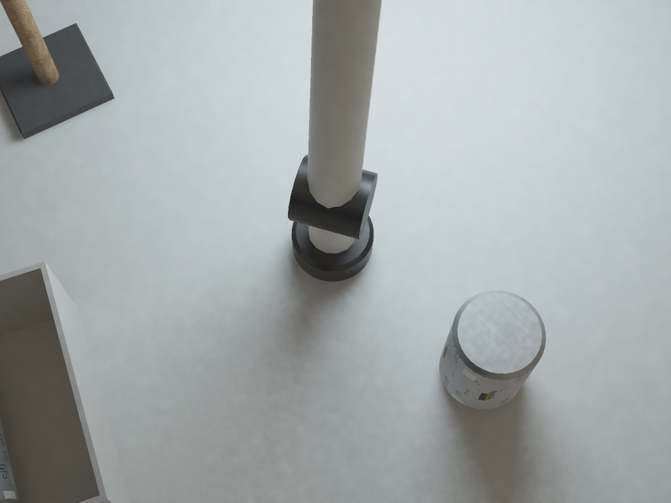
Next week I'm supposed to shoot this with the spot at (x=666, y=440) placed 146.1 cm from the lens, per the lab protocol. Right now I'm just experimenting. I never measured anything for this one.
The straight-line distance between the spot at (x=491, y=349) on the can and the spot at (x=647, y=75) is 37.9 cm.
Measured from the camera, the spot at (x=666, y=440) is 91.3 cm away.
